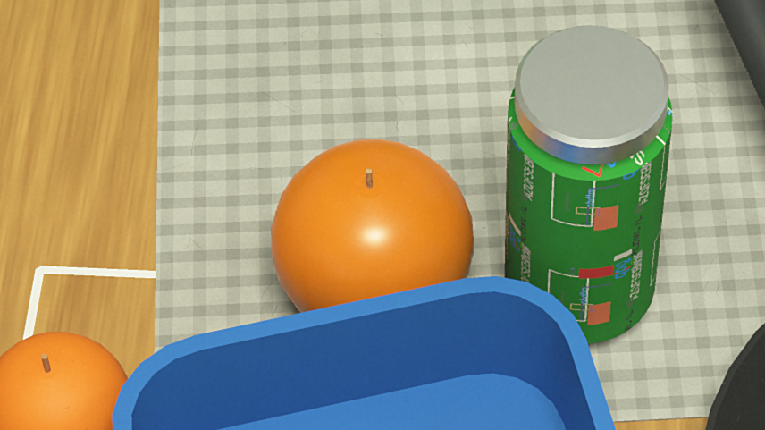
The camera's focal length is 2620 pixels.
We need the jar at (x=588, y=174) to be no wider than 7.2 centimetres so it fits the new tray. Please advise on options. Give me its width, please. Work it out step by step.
Distance ~ 103.3 cm
Endpoints: (506, 175), (664, 191)
Size in the image = sqrt((664 - 506)**2 + (191 - 175)**2) = 159 px
Real size = distance * size in the image / focal length = 103.3 * 159 / 2620 = 6.3 cm
